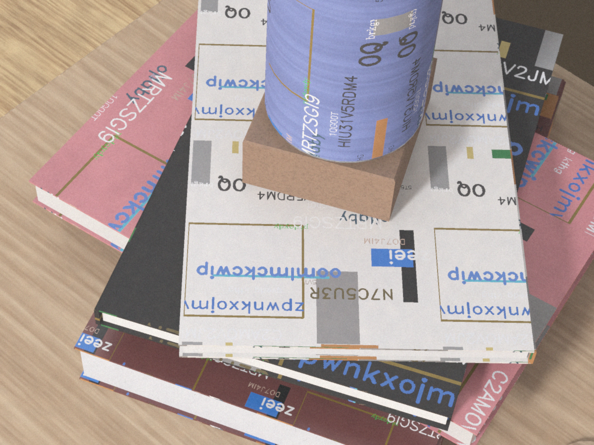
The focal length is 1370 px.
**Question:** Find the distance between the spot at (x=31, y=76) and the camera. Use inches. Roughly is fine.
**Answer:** About 64 inches.

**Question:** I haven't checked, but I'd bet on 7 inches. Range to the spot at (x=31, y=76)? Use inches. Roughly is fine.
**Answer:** 64 inches, roughly.

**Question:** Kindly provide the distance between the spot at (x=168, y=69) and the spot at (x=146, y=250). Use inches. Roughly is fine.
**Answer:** It comes to 4 inches.

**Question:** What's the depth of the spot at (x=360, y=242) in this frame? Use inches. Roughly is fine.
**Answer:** The camera is 22 inches from the spot at (x=360, y=242).

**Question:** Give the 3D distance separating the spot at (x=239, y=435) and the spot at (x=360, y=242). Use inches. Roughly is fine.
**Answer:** Somewhere around 4 inches.

